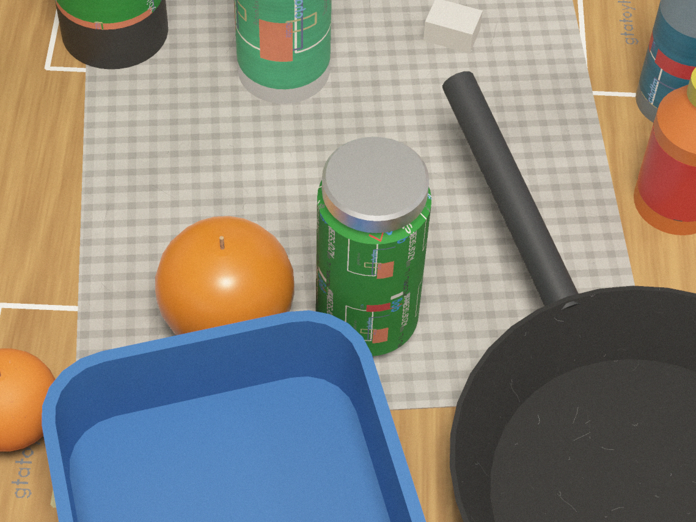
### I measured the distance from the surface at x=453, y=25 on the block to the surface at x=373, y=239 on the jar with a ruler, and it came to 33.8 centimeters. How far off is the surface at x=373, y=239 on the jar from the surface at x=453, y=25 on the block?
33.8 centimeters

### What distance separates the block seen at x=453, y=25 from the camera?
125.2 centimeters

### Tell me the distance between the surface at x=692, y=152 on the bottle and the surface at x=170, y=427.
41.6 centimeters

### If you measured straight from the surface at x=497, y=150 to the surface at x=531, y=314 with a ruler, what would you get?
13.1 centimeters

